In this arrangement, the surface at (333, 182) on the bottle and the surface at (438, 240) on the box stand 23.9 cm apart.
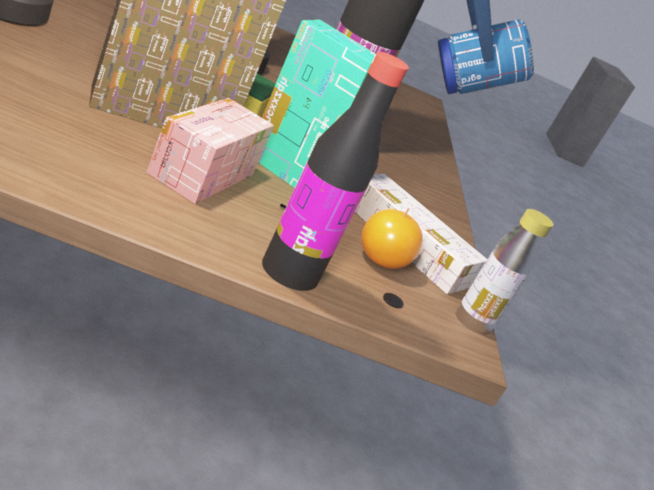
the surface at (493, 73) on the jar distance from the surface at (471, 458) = 99.3 cm
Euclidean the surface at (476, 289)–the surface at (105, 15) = 73 cm
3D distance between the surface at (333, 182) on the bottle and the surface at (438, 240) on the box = 23.9 cm
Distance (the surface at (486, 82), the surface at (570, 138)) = 315 cm
